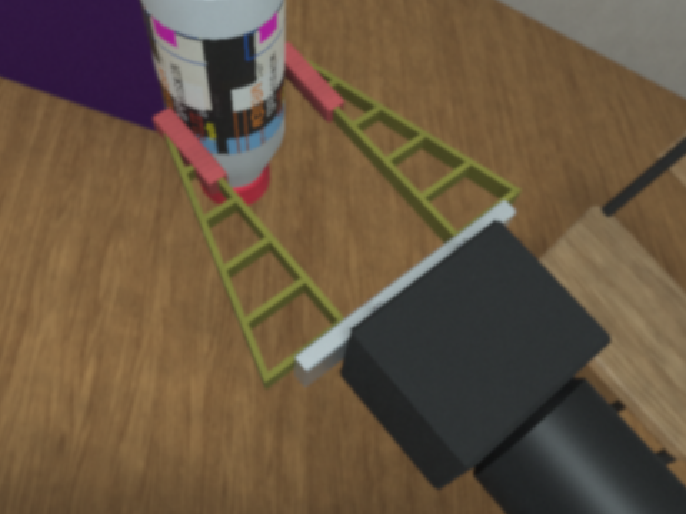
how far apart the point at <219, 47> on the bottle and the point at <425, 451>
As the crow flies, the point at <219, 47> on the bottle to the point at <425, 451> is 131 millimetres.
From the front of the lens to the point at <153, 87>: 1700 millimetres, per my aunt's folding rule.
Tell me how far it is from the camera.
The depth at the point at <153, 87> is 1700 millimetres.
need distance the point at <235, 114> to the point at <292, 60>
In the real scene, the point at <235, 114> and the point at <292, 60> are separated by 38 millimetres, point to point.
